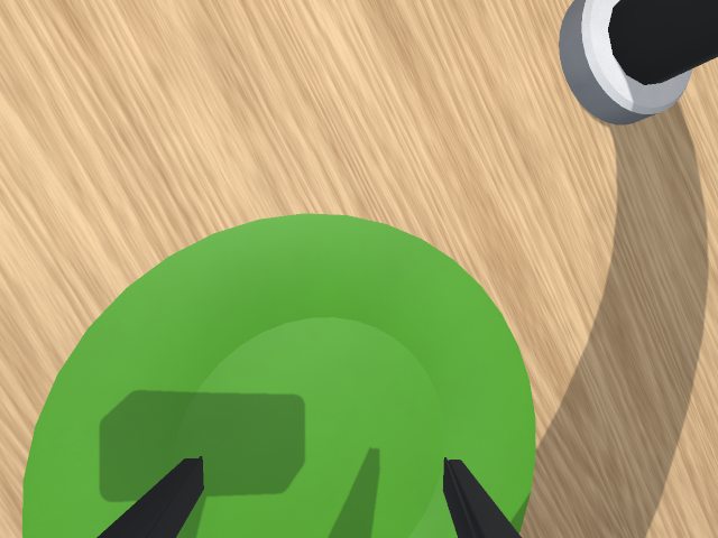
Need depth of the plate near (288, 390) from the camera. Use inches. 7.2
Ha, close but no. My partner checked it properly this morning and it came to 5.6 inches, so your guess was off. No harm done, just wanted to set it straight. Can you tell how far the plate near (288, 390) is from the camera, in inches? 5.6
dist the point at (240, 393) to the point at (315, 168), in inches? 3.5
